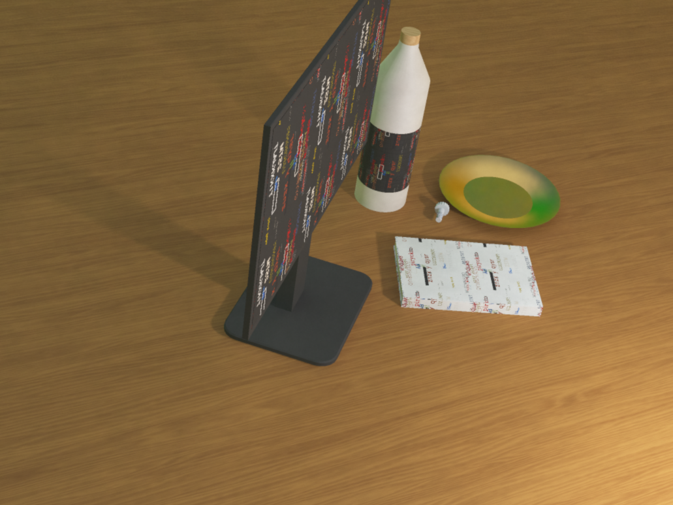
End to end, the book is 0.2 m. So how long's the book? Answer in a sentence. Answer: Along its longest axis, the book measures 0.2 m.
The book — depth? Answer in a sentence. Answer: The depth of the book is 1.6 m.
